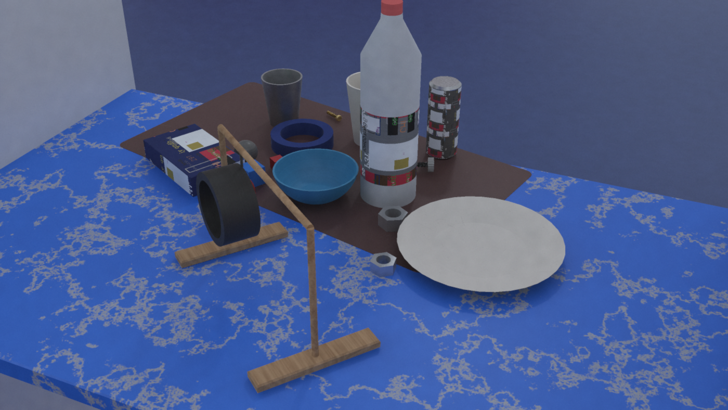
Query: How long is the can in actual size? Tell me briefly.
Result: Around 5.5 inches, longest side.
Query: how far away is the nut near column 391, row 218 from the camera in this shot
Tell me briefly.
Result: I'd say 46.8 inches.
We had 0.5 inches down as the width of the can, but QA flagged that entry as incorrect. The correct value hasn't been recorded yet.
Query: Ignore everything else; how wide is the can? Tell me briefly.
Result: Somewhere near 2 inches.
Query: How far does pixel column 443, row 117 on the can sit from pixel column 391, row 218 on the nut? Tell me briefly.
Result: It comes to 9.2 inches.
